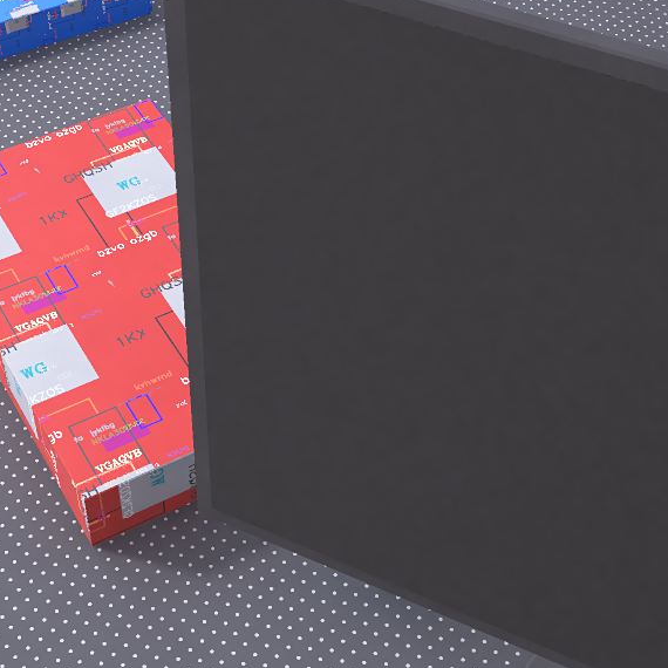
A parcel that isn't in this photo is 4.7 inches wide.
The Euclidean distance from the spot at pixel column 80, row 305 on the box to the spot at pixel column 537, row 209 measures 20.7 inches.
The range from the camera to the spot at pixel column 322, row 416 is 24.8 inches.
